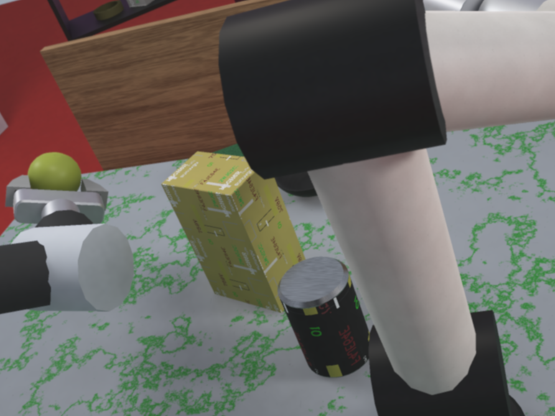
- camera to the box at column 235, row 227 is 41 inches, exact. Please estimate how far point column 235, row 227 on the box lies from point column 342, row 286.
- 8 inches.
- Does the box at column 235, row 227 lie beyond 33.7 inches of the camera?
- Yes.
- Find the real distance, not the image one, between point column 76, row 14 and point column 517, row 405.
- 253 inches.
